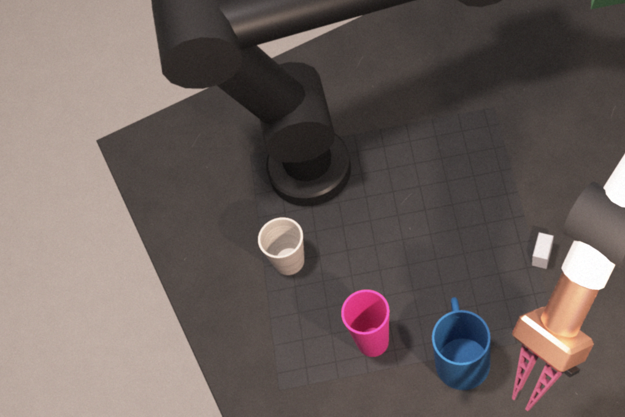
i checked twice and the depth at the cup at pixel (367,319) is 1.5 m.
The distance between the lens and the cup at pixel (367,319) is 1.5 m.
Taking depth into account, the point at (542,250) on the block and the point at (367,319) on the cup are 0.27 m apart.
